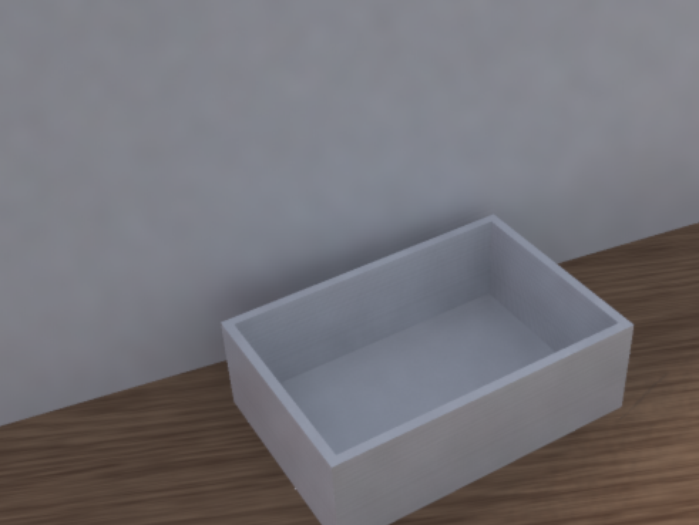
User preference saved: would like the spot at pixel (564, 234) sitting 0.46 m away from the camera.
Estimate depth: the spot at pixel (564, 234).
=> 0.427 m
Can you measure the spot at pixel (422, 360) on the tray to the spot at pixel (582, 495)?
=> 0.08 m
